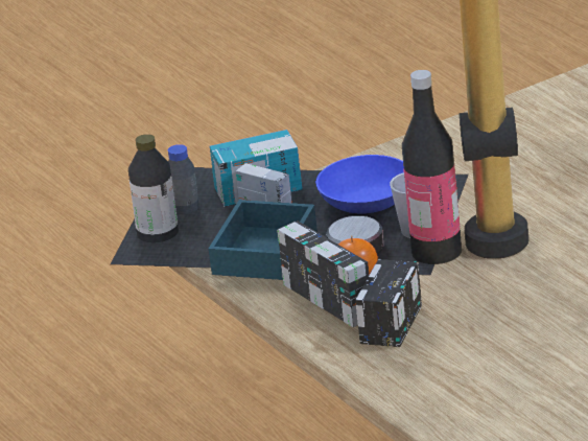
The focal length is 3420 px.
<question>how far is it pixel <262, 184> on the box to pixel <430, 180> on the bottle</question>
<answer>Approx. 33 centimeters</answer>
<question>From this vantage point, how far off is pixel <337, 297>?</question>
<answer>Approx. 500 centimeters</answer>
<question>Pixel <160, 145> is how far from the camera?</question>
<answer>Approx. 683 centimeters</answer>
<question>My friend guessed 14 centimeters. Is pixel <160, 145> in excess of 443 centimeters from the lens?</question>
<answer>Yes</answer>
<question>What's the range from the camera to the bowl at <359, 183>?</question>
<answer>Approx. 535 centimeters</answer>
